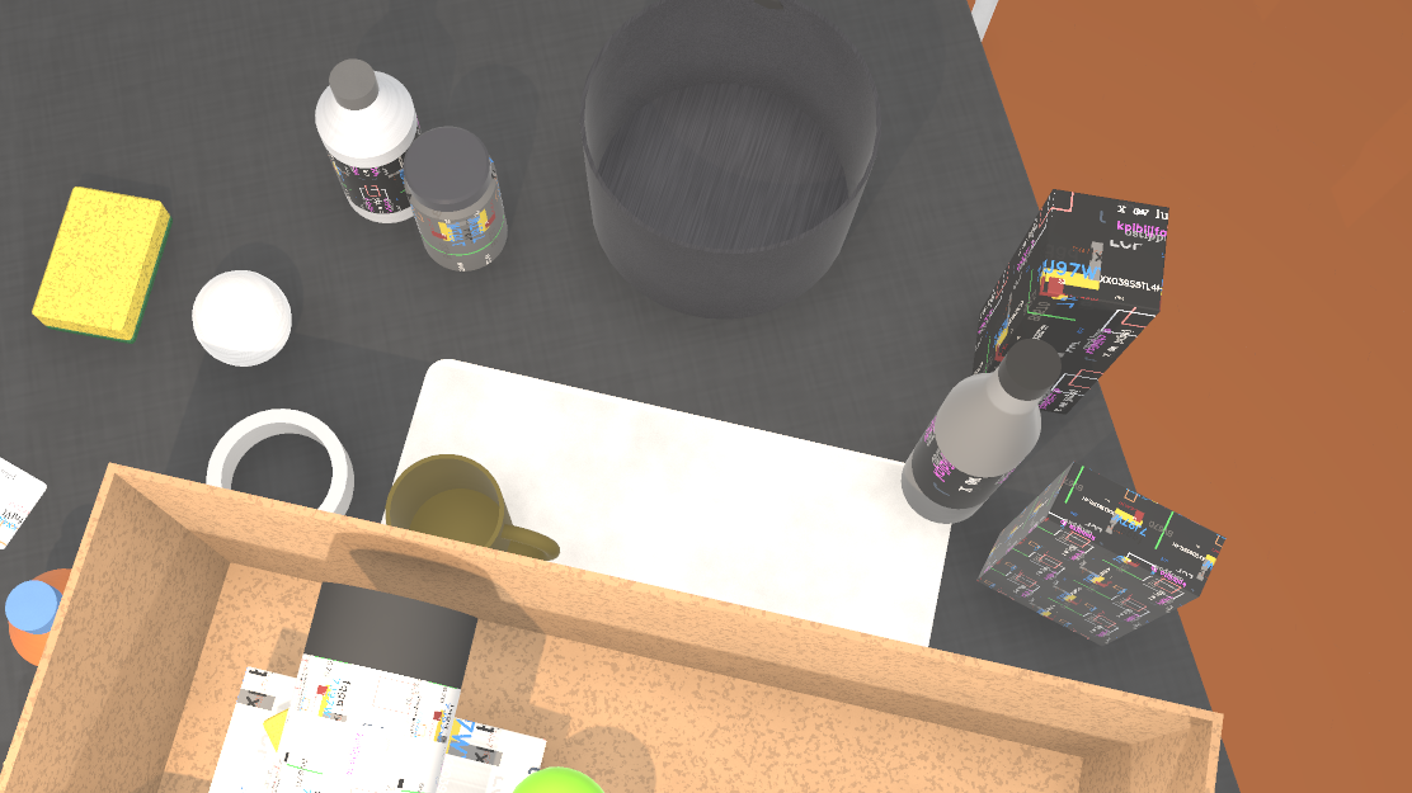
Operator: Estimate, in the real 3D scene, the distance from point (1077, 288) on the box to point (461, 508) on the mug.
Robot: 43 centimeters.
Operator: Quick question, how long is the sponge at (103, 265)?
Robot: 11 centimeters.
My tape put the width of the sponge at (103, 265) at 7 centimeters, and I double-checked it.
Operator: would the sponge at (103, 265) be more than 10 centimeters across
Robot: No.
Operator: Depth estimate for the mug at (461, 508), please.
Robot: 91 centimeters.
